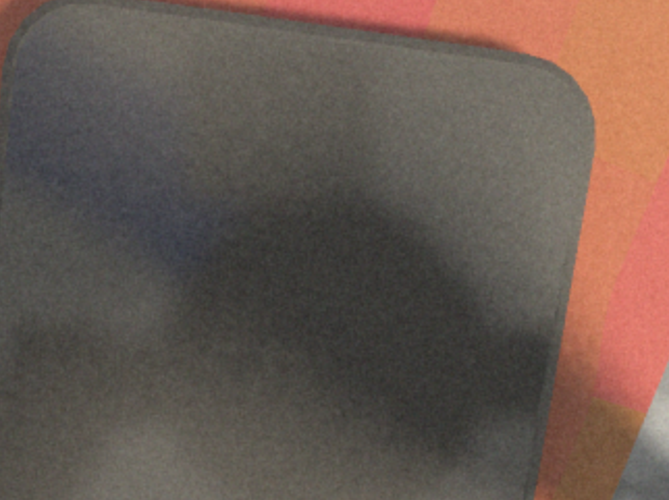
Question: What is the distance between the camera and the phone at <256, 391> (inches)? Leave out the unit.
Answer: 5.3

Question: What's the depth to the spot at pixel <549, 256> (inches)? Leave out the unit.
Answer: 5.3

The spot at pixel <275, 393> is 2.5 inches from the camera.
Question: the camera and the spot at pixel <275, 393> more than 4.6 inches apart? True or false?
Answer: False

